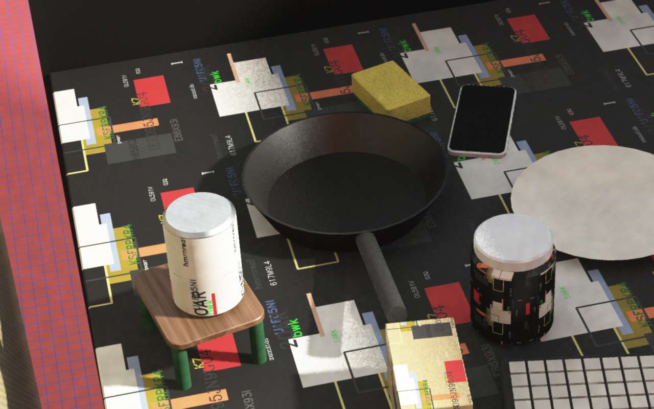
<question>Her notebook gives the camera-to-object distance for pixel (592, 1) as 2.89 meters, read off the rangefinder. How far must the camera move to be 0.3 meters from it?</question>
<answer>2.59 meters.</answer>
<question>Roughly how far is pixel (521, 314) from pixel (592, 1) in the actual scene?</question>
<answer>0.91 meters.</answer>
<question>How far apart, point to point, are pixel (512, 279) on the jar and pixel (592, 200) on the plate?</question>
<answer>0.36 meters.</answer>
